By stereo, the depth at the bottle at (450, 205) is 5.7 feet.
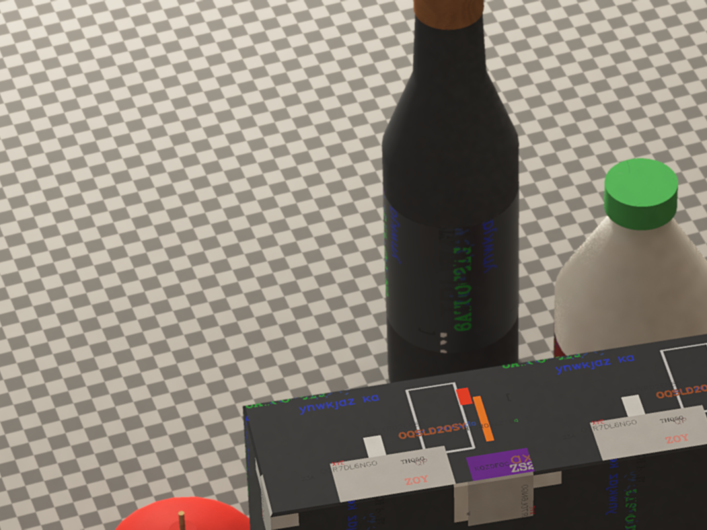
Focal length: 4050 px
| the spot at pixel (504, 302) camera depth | 5.9 feet |
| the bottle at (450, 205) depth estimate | 5.7 feet |
